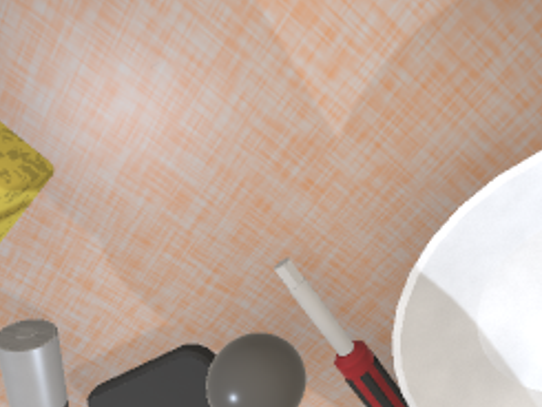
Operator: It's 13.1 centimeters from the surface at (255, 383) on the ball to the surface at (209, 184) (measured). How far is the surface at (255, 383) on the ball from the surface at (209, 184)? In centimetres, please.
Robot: 13.1
